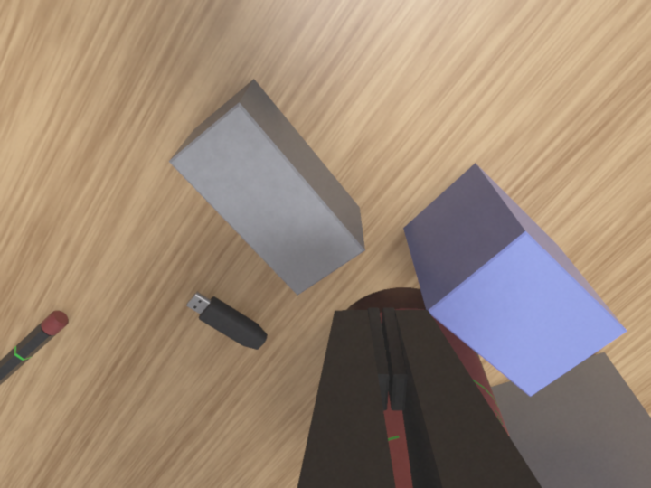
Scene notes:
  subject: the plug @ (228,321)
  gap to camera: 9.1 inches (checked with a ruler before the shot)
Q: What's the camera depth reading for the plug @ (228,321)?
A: It's 9.1 inches away.
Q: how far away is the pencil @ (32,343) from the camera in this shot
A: 9.4 inches.
